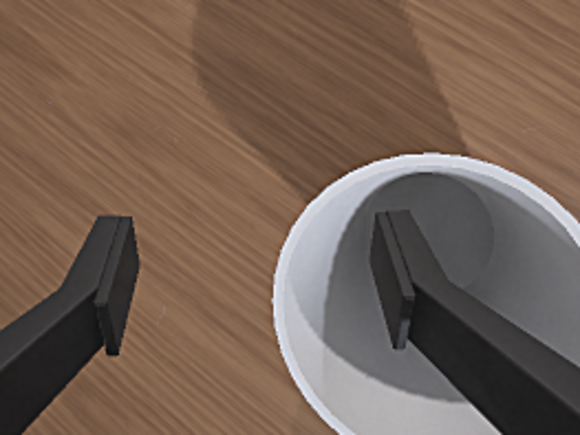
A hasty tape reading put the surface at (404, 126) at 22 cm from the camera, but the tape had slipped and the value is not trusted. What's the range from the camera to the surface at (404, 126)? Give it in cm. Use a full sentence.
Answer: The depth of the surface at (404, 126) is 22.9 cm.
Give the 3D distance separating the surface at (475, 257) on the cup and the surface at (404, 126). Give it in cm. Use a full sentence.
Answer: A straight line from the surface at (475, 257) on the cup to the surface at (404, 126) would be 6.1 cm long.
